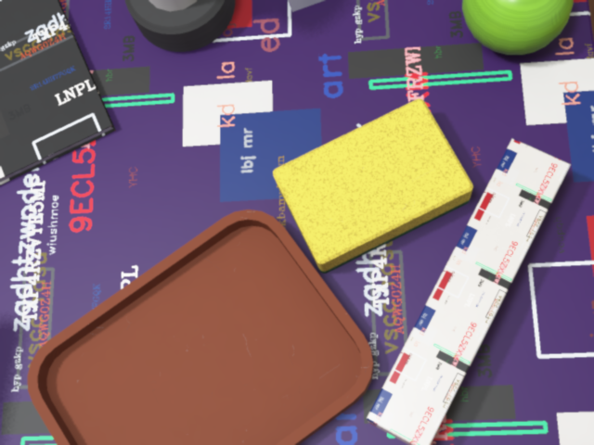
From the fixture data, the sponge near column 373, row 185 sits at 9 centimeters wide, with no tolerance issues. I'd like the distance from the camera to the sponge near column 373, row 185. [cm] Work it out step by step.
Real span ≈ 9.0 cm (as stated)
Edges: (349, 133), (400, 236)
Span in pixels = √((400 − 349)² + (236 − 133)²) = 115 px
Focal length ≈ 880 px
Depth = focal length × real span ÷ span in pixels = 880 × 9.0 ÷ 115 = 68.9 cm
